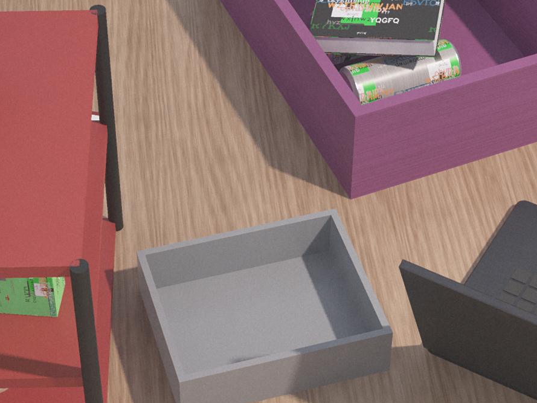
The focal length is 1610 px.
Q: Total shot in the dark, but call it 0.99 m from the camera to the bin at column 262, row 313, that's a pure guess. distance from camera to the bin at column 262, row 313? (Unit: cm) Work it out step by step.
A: Physical size ≈ 21.3 cm
Edges: (155, 336), (370, 285)
Size in the image = sqrt((370 - 155)^2 + (336 - 285)^2) = 221 px
Depth = focal length * physical size / size in the image = 1610 * 21.3 / 221 = 155.2 cm
